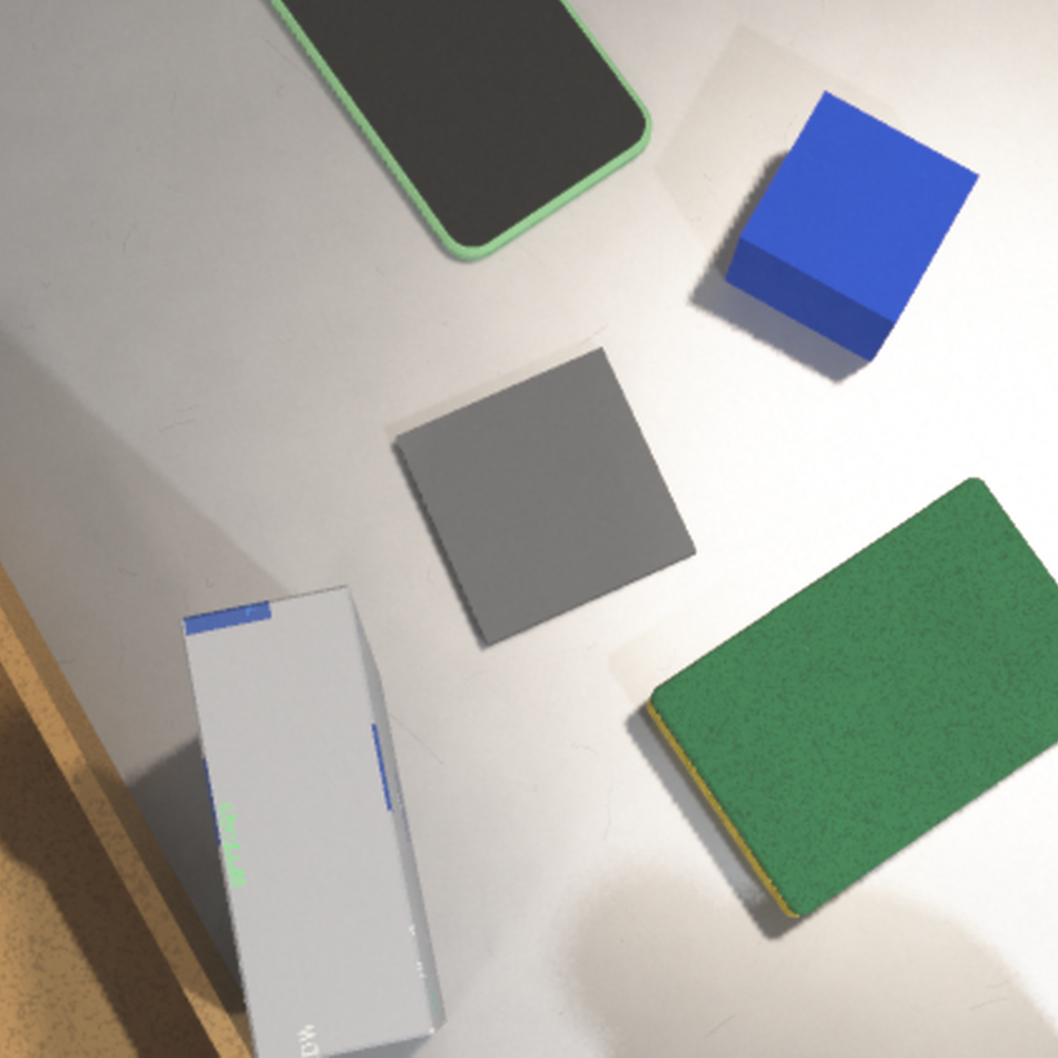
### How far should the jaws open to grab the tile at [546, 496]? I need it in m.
Roughly 0.066 m

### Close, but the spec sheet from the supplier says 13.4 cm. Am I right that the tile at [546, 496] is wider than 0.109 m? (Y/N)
Y

